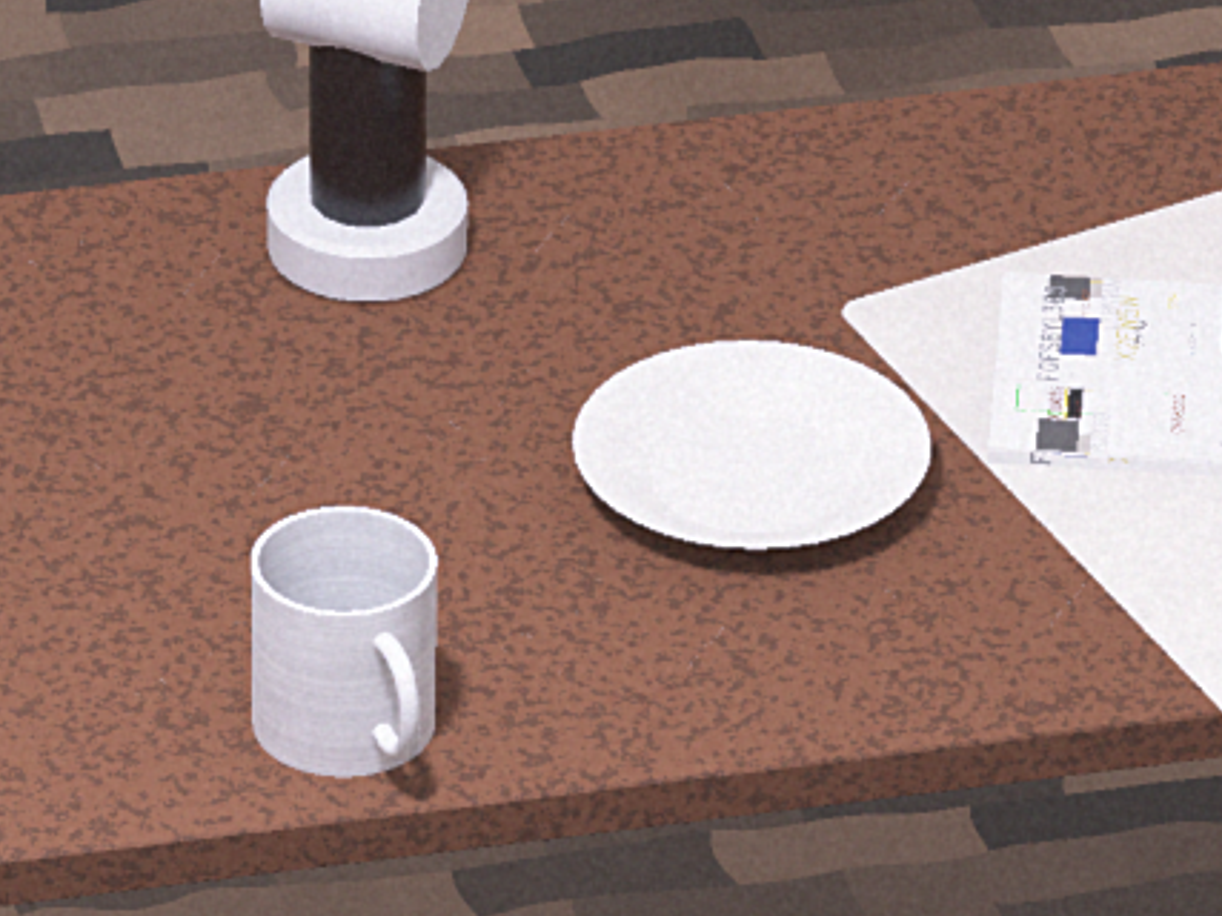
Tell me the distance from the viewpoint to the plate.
Looks like 5.38 m.
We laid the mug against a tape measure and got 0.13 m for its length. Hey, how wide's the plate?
0.18 m wide.
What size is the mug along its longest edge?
I'll go with the given 0.13 m.
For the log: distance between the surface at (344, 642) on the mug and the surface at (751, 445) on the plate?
I get 0.35 m.
